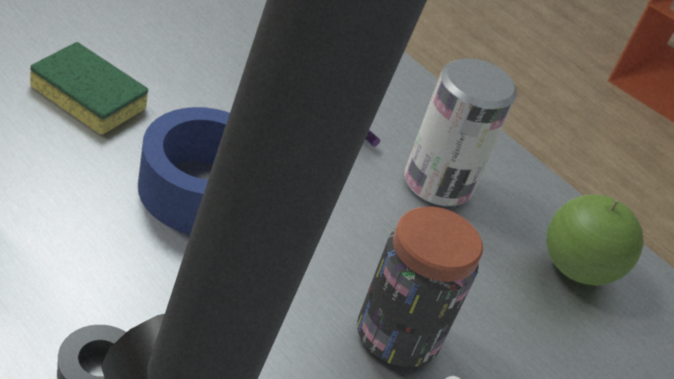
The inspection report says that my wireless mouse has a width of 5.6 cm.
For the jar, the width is 6.6 cm.
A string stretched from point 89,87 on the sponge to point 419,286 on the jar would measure 37.4 cm.
